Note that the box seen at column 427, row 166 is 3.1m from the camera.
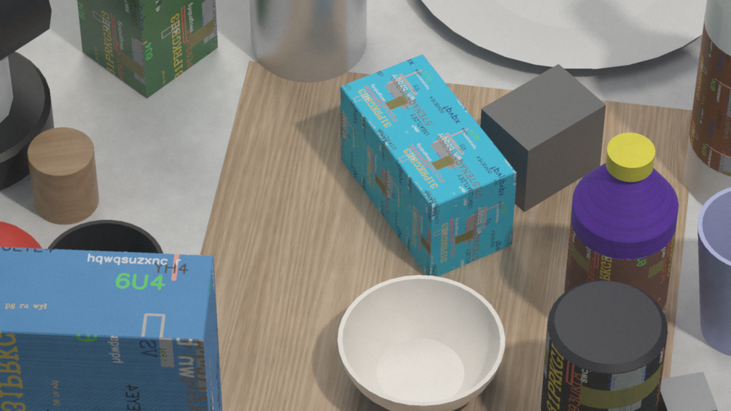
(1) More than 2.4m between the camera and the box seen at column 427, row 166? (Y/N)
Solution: Y
